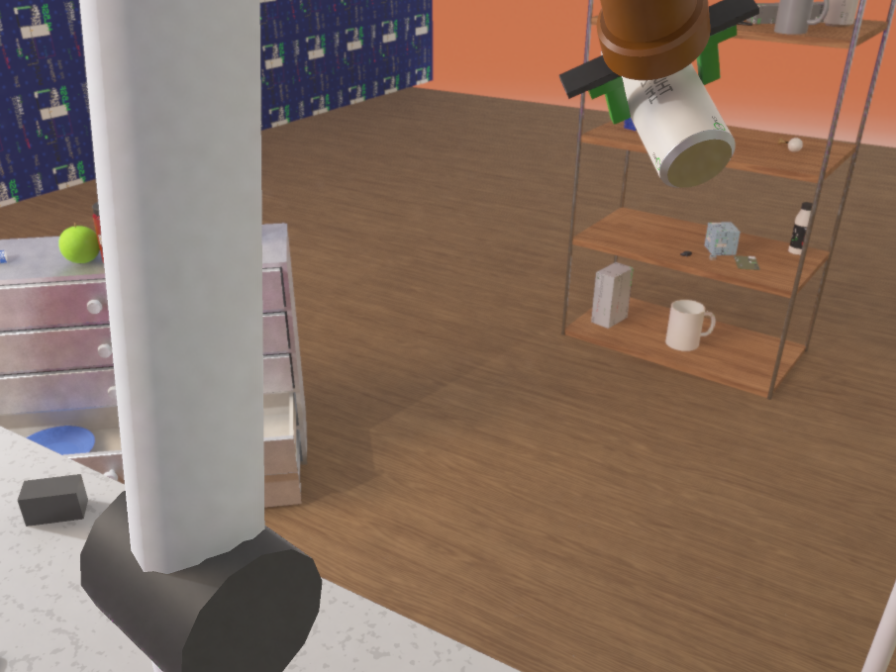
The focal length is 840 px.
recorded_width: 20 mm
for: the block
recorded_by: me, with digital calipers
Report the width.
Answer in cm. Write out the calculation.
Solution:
Physical span: about 2.0 cm, as given
So the width is 2.0 cm.
